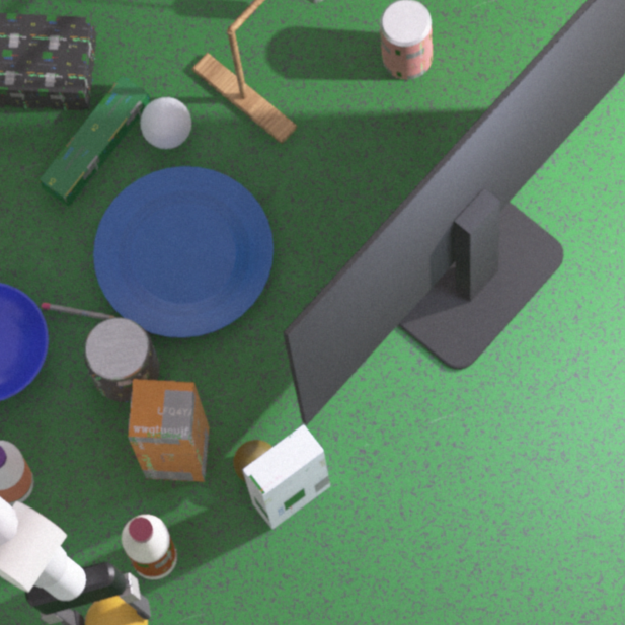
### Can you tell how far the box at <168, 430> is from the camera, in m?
3.48

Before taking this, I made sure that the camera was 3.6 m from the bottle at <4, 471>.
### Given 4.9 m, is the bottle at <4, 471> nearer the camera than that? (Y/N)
Y

